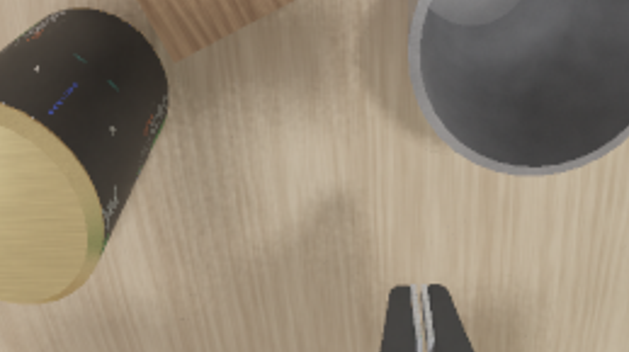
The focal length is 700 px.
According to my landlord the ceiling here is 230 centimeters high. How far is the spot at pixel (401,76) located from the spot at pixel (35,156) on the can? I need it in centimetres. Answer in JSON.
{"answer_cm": 16.1}
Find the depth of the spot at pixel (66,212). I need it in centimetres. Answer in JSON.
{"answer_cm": 20}
